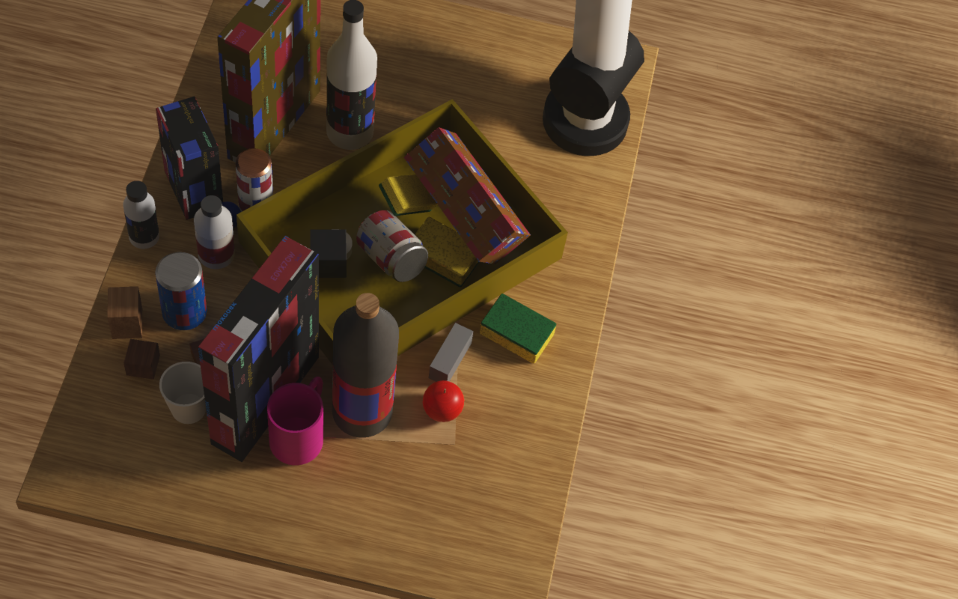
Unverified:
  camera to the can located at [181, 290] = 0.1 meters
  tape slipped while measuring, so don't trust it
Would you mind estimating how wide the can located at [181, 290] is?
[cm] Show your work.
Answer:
Depth ≈ 235.0 cm
Endpoints: (158, 294), (204, 288)
Size in pixels = √((204 − 158)² + (294 − 288)²) = 46 px
Focal length ≈ 1640 px
Actual size = depth × size in pixels / focal length = 235.0 × 46 / 1640 = 6.6 cm
